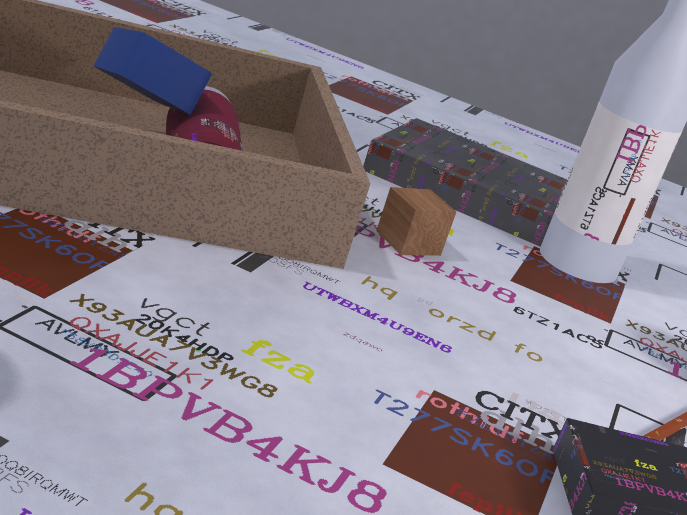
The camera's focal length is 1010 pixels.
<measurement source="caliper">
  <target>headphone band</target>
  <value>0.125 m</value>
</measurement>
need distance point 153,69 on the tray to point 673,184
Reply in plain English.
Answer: Roughly 0.759 m in a straight line.
